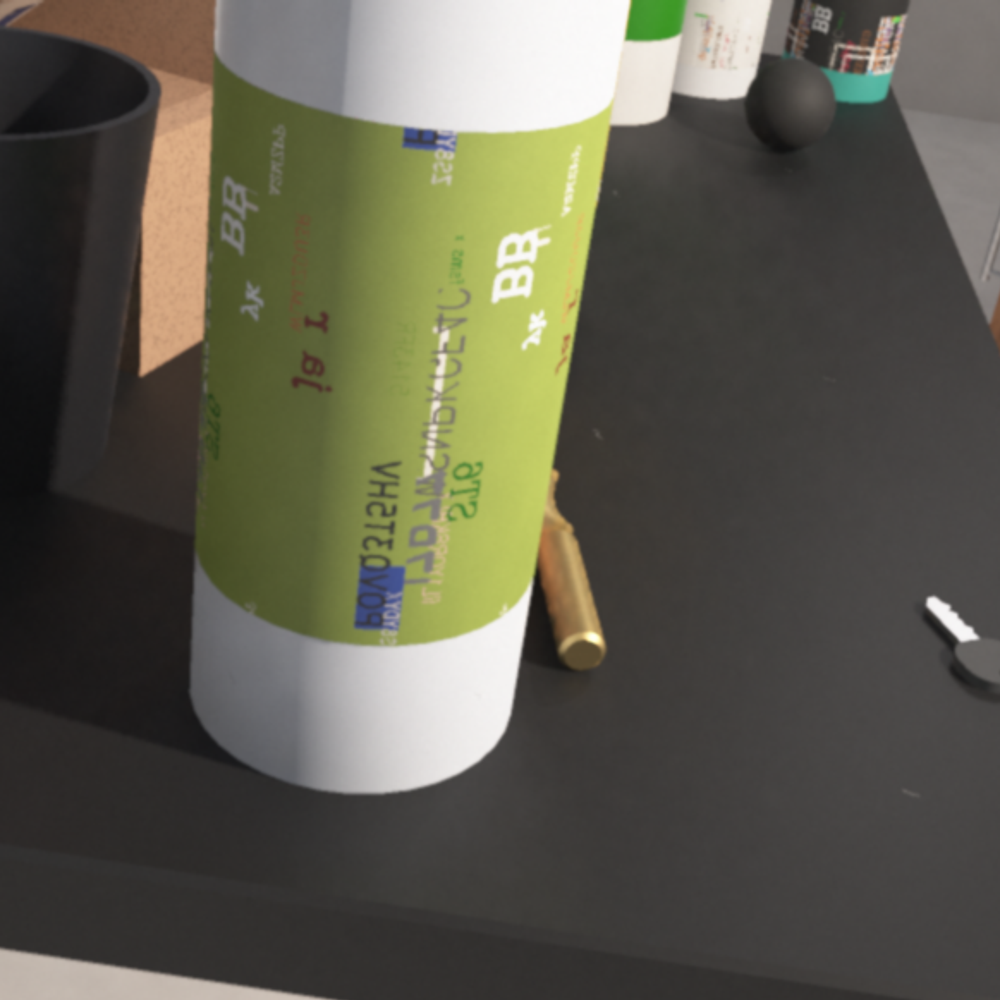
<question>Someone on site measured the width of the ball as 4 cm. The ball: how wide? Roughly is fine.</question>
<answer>4 cm</answer>
